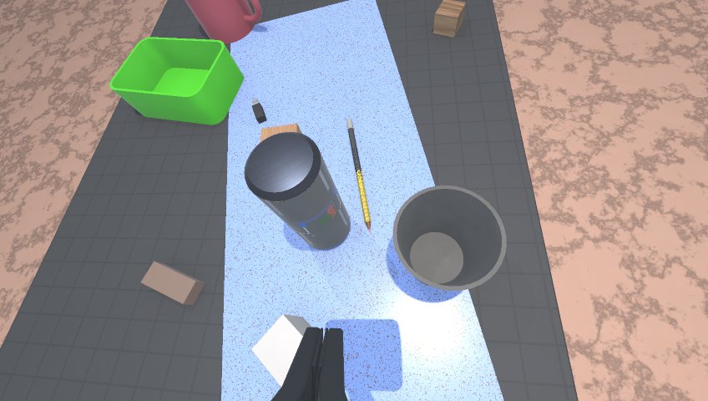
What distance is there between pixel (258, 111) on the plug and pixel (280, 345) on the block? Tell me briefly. About 28.4 cm apart.
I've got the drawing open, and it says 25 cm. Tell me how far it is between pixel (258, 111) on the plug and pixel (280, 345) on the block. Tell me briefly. 25 cm
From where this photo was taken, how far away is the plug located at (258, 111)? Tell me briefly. It's 33.3 cm away.
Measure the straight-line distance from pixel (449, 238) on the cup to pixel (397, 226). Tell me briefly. Straight line: 7.8 cm.
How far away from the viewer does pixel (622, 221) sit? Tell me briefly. It's 83 cm away.
